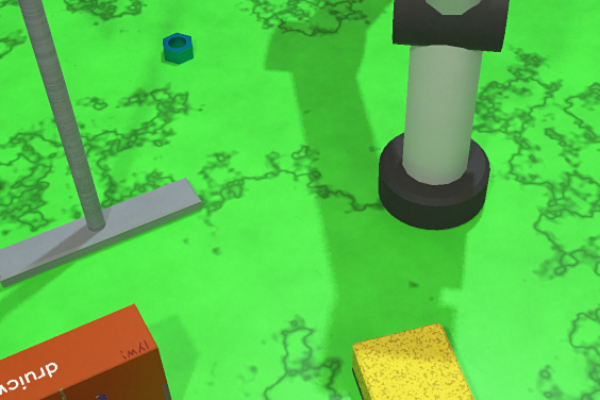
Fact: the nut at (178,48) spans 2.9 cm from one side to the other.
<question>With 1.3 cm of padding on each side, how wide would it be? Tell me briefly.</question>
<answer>It works out to 5.5 cm.</answer>
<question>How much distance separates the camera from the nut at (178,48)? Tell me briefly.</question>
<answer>The z-distance from the camera to the nut at (178,48) is 97.8 cm.</answer>
